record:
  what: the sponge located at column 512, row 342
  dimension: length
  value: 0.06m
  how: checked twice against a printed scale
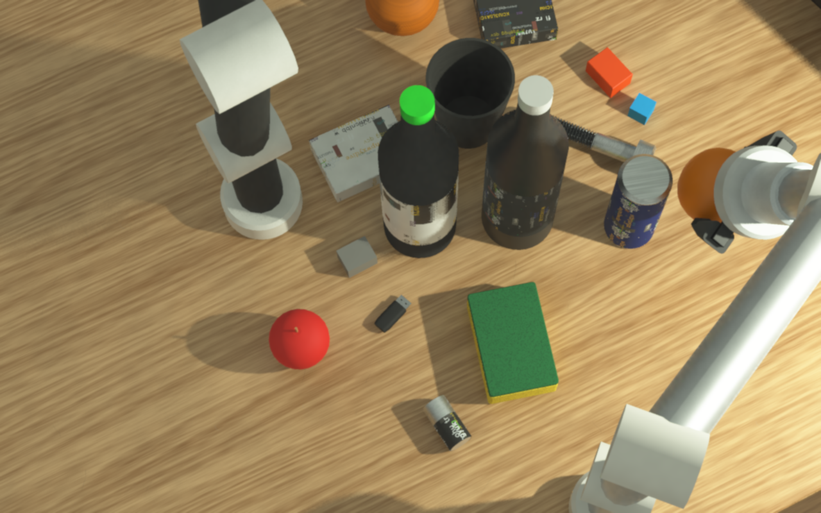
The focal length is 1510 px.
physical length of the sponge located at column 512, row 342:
0.06m
